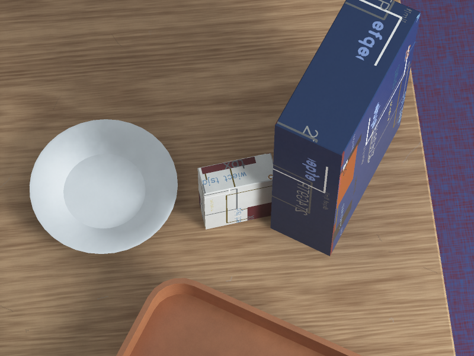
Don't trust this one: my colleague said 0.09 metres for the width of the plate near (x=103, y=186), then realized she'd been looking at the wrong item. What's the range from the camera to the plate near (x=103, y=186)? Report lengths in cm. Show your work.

Real size ≈ 14.1 cm
Edge pixels: (29, 186), (177, 186)
Apparent size = 177 - 29 = 148 px
Focal length ≈ 1790 px
Distance = focal length * real size / apparent size = 1790 * 14.1 / 148 = 170.5 cm
